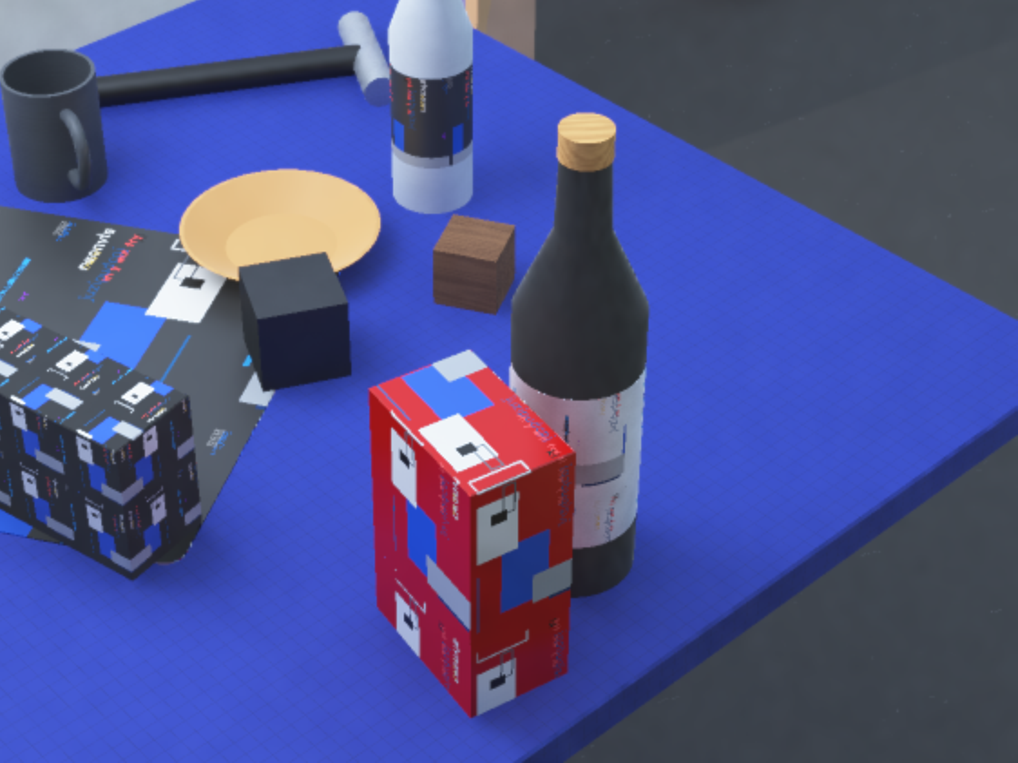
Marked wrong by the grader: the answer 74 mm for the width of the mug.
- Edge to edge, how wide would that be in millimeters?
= 67
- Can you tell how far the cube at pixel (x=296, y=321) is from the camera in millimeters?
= 1384
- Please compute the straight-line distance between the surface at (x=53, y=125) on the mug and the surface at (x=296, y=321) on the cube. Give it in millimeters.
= 291
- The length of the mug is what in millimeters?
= 115
